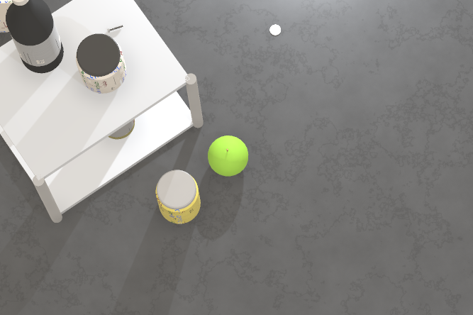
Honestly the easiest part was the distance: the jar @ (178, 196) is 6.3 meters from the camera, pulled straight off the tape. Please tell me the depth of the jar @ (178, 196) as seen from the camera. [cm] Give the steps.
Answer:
Depth ≈ 630.0 cm, as given
Answer: 630.0 cm
